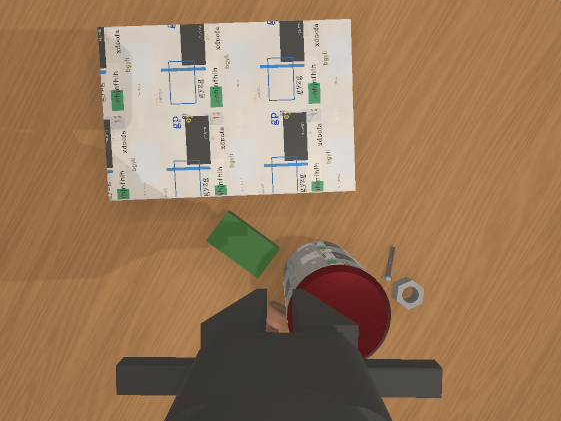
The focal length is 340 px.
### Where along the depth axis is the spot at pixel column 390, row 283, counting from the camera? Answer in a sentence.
I'd estimate 350 millimetres.

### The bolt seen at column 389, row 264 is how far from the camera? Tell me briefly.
Roughly 343 millimetres from the viewpoint.

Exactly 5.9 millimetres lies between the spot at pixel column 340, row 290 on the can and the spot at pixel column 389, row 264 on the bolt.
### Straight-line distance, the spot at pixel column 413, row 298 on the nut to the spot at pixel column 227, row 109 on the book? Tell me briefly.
261 millimetres or so.

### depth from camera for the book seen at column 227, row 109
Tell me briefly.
317 millimetres or so.

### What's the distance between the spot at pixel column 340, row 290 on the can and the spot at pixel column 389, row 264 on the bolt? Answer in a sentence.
It looks closer to 126 millimetres, so I'd double-check that 5.9 millimetres.

